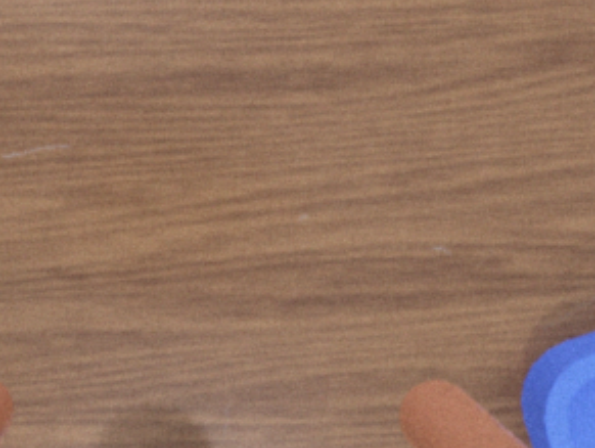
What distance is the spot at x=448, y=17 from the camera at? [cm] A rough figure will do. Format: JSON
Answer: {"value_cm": 19}
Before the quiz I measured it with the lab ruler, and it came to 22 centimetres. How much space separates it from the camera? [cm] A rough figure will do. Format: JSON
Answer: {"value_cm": 22}
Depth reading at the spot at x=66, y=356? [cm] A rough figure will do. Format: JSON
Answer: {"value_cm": 20}
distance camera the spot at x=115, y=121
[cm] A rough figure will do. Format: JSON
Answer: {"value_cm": 20}
